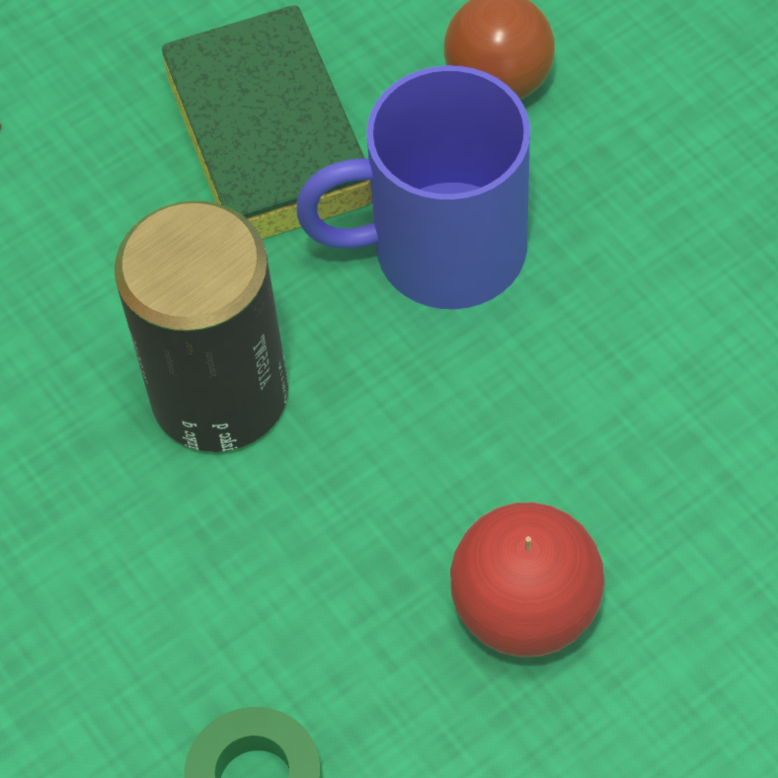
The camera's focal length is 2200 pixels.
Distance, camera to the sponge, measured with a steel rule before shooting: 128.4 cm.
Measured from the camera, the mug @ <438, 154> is 126.9 cm away.
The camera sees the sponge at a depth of 128.4 cm.
